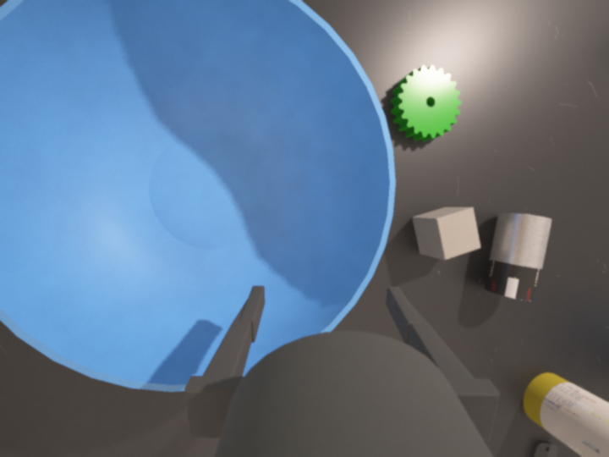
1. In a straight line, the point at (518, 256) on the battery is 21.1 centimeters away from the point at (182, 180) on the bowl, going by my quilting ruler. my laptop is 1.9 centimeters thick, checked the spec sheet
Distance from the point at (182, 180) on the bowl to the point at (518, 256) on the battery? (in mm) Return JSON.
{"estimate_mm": 211}
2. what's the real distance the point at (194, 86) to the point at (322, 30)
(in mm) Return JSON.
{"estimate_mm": 73}
